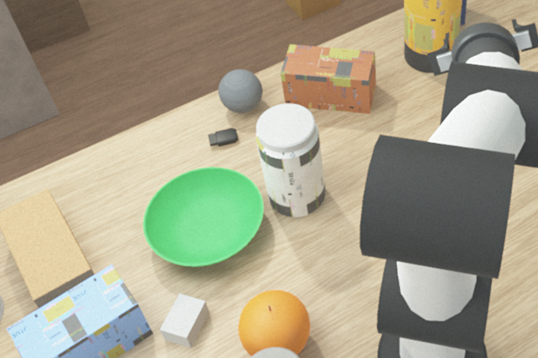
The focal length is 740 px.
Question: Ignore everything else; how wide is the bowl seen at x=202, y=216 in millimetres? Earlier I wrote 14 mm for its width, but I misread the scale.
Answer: 157 mm

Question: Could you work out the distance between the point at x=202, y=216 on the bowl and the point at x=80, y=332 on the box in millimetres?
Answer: 234 mm

